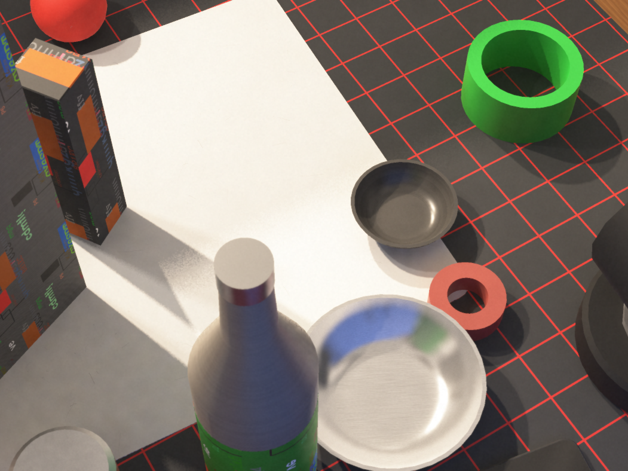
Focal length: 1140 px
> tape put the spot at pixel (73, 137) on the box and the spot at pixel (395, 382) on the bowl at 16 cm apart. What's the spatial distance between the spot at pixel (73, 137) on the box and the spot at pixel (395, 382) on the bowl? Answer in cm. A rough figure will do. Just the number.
16
